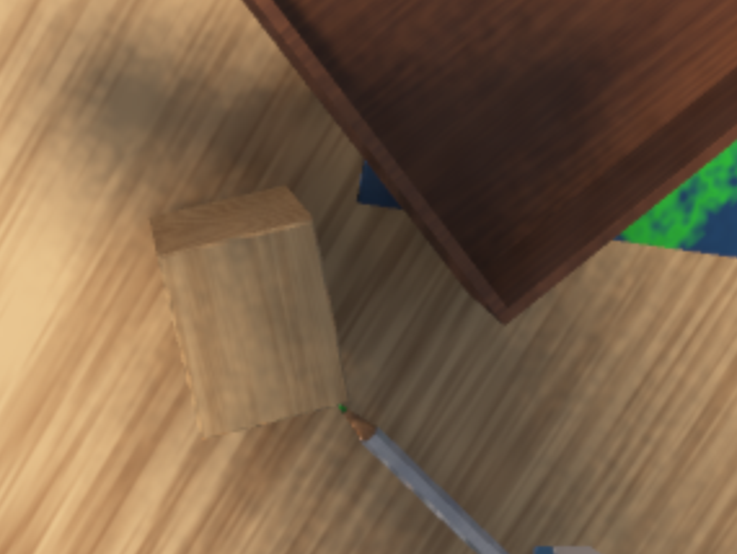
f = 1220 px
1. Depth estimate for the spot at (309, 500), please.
That's 42.8 cm.
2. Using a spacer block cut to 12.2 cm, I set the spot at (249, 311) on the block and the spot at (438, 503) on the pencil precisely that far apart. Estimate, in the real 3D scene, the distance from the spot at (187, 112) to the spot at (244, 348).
Straight line: 8.3 cm.
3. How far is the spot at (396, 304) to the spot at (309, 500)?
Straight line: 7.6 cm.
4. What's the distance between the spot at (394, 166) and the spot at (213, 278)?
It comes to 6.3 cm.
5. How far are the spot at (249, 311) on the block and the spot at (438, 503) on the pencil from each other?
Straight line: 12.2 cm.
